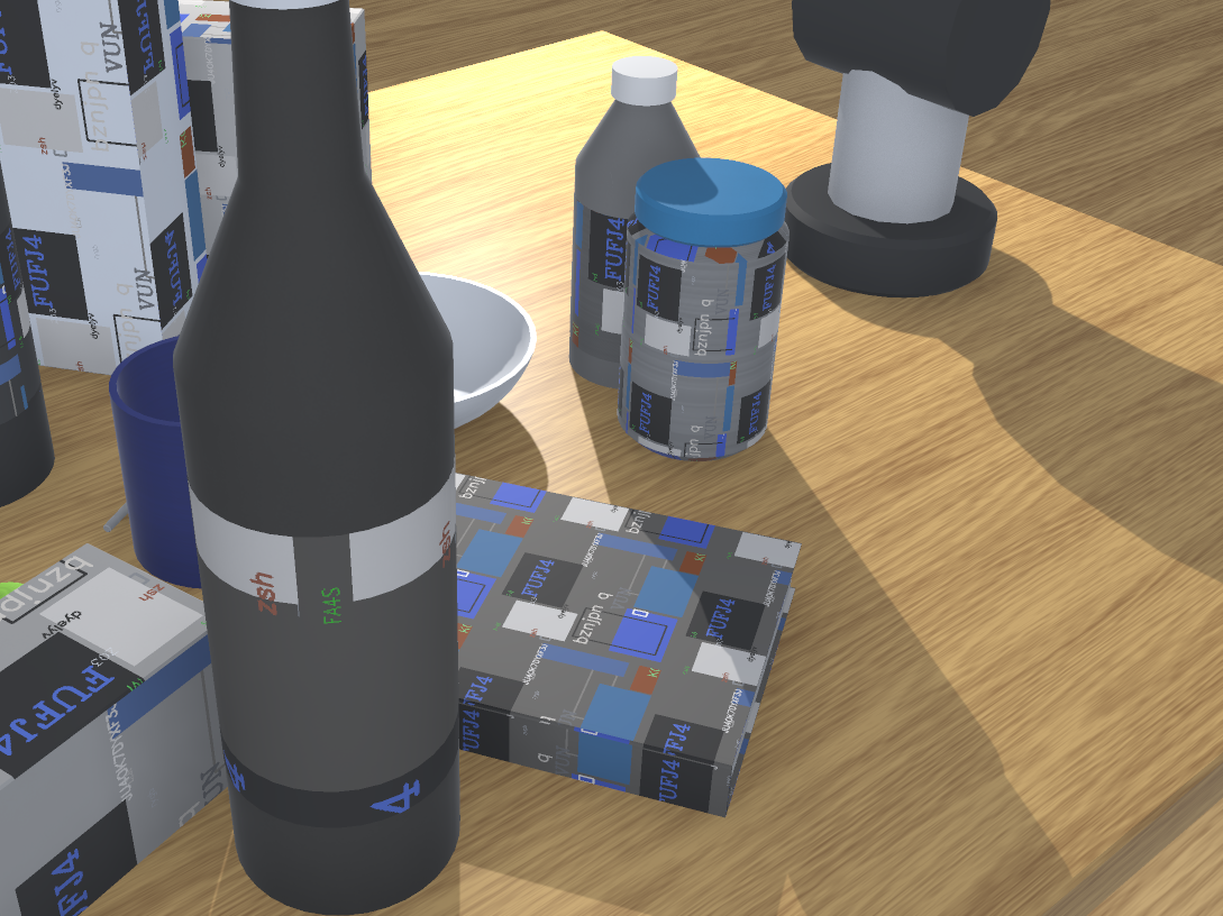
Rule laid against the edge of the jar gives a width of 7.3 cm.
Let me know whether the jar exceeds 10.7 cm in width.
No.

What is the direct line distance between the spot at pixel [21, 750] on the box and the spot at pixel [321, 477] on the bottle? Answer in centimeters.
Roughly 14.5 cm.

